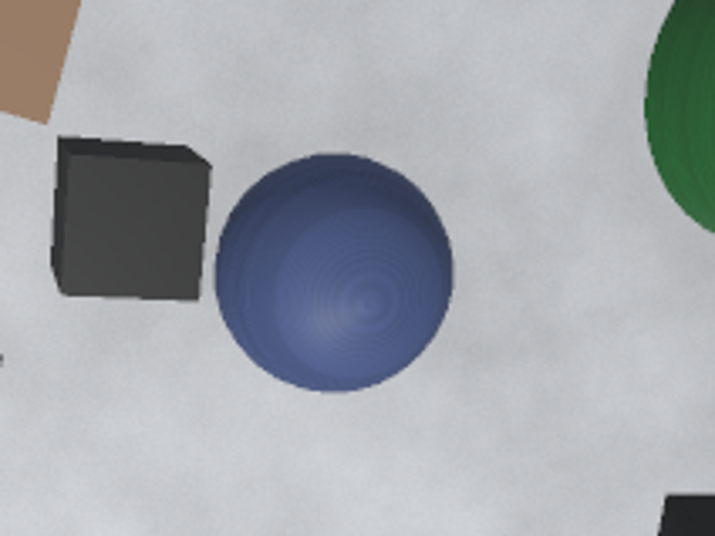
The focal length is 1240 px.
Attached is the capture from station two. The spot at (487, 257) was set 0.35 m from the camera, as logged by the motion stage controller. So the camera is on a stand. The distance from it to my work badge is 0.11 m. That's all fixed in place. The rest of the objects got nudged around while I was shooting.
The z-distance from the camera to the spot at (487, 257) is 0.35 m.
